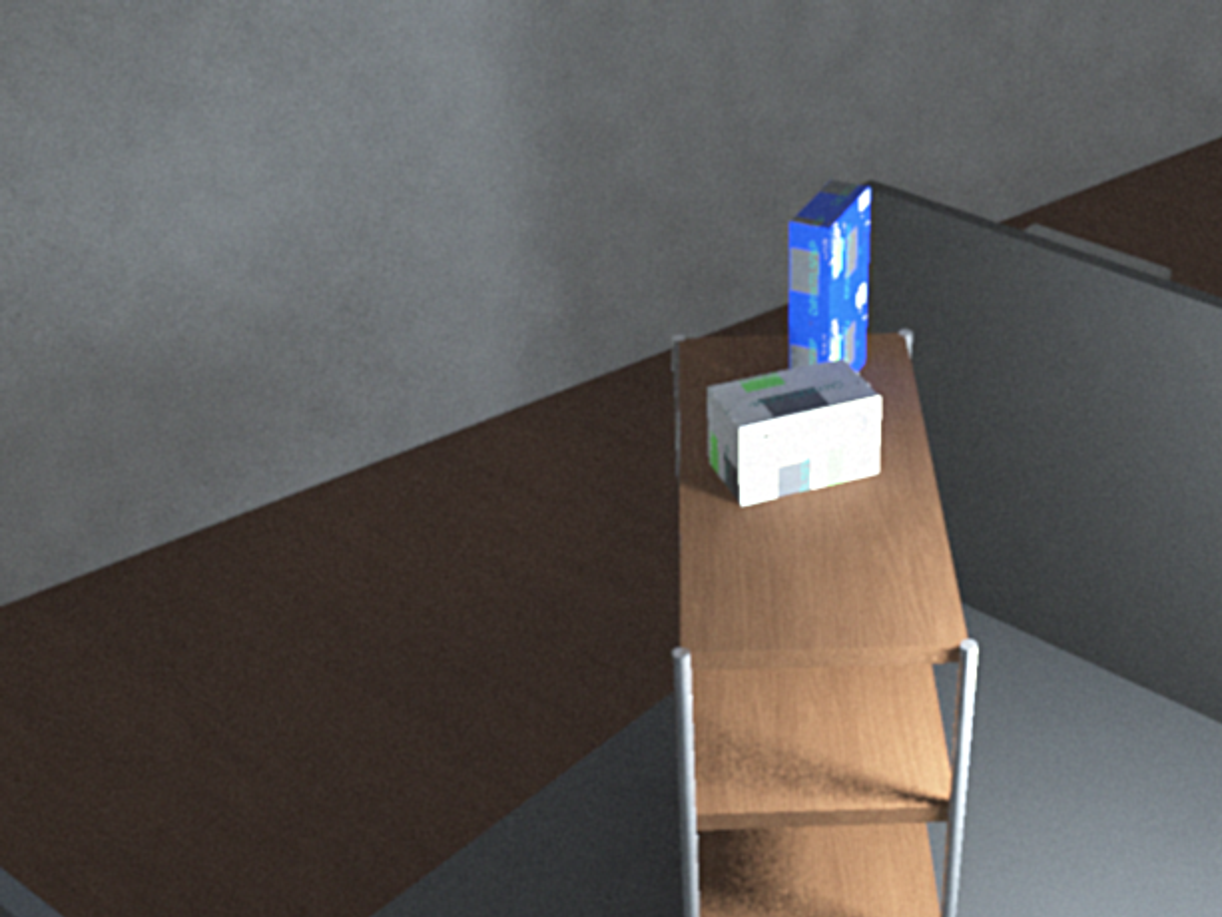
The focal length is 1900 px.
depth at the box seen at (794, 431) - 151 centimeters
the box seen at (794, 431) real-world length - 14 centimeters
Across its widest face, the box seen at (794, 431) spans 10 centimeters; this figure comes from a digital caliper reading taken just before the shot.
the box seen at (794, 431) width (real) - 10 centimeters
